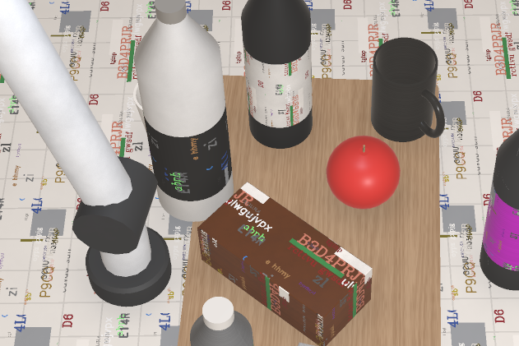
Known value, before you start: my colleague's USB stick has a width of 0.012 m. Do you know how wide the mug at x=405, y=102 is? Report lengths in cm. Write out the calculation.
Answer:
Depth ~ 154.7 cm
Endpoints: (372, 89), (434, 89)
Span in the image = 434 - 372 = 62 px
Focal length ~ 1340 px
True span = depth * span in the image / focal length = 154.7 * 62 / 1340 = 7.2 cm
